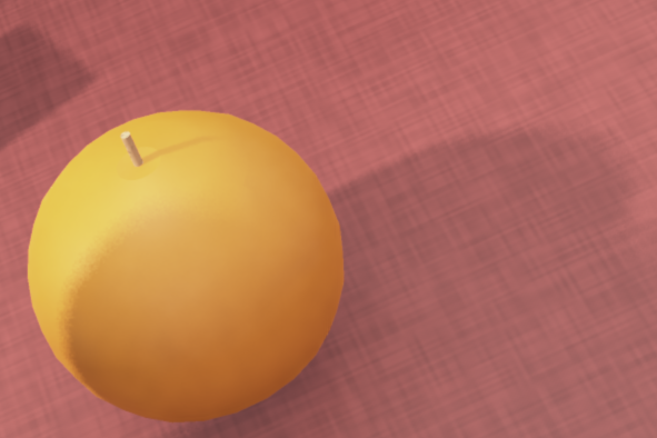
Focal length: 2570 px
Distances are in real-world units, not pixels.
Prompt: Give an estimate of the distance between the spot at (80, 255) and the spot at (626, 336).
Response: about 14.4 centimetres

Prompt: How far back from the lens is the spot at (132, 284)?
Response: about 64.5 centimetres

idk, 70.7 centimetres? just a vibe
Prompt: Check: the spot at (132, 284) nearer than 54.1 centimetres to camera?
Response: no

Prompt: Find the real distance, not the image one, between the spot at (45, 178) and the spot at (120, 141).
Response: about 12.4 centimetres

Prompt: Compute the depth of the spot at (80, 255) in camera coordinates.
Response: about 65.2 centimetres

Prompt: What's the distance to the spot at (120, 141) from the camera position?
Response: about 66.9 centimetres

